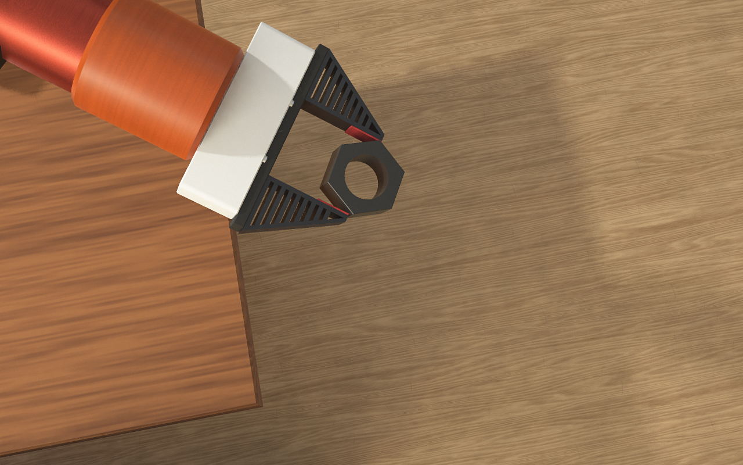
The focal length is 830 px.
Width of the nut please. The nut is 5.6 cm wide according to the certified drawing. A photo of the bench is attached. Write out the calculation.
True size = 5.6 cm (as stated)
So the width is 5.6 cm.
